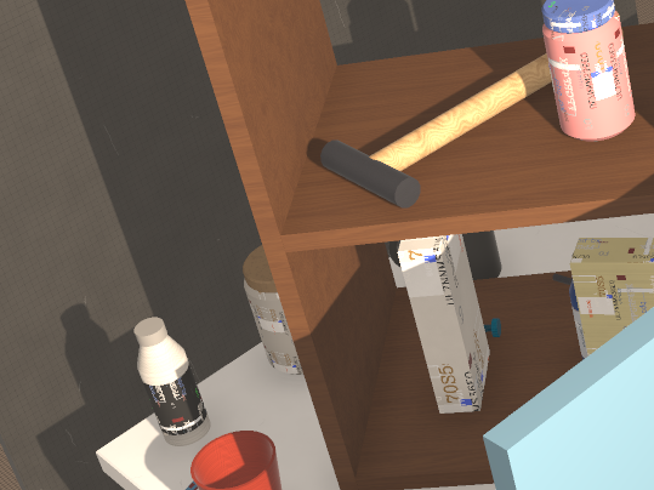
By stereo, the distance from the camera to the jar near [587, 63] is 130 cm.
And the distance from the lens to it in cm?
The camera is 130 centimeters from the jar near [587, 63].

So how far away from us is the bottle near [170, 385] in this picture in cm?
The camera is 158 centimeters from the bottle near [170, 385].

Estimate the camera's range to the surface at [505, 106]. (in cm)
It's 142 centimeters away.

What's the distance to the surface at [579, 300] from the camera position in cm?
141 centimeters from the camera.

